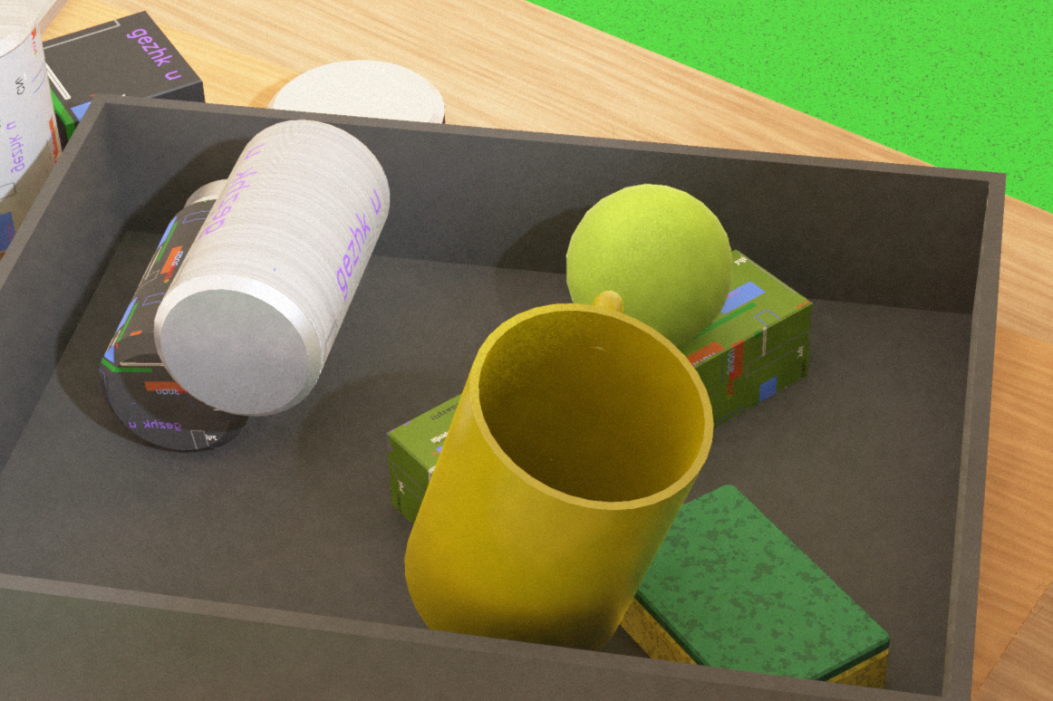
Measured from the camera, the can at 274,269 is 896 millimetres away.
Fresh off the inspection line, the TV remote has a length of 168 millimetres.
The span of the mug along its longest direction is 120 millimetres.
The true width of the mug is 80 millimetres.
